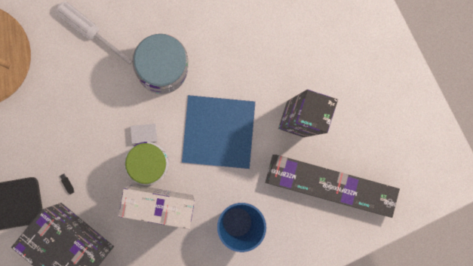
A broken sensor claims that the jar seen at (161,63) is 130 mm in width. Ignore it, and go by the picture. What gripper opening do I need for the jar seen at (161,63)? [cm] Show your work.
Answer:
Depth ~ 107.2 cm
Edges: (133, 64), (187, 64)
Size in the image = 187 - 133 = 54 px
Focal length ~ 780 px
Actual size = depth * size in the image / focal length = 107.2 * 54 / 780 = 7.4 cm
